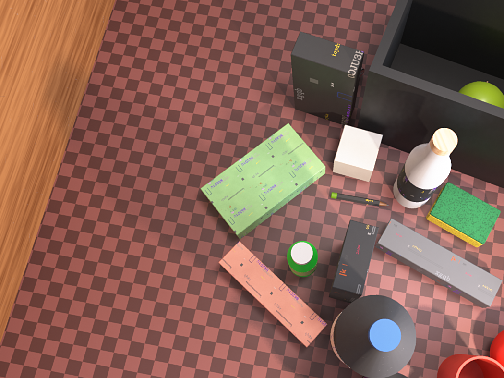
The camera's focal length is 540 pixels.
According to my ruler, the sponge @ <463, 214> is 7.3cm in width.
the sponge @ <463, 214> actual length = 10.3cm
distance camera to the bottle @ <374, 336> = 55.6cm
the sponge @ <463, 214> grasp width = 7.3cm
